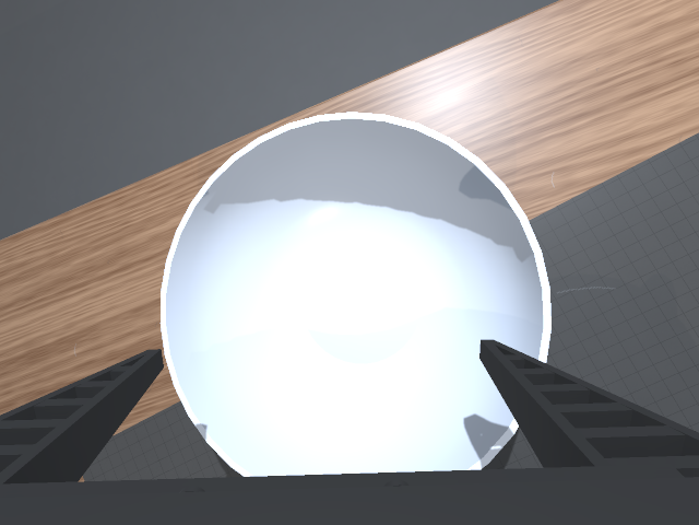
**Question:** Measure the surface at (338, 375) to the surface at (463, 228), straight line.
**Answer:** 108 millimetres

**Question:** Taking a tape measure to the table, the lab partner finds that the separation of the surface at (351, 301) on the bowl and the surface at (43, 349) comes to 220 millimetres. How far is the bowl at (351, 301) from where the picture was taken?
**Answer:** 233 millimetres

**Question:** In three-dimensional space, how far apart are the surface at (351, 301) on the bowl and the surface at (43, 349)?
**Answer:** 220 millimetres

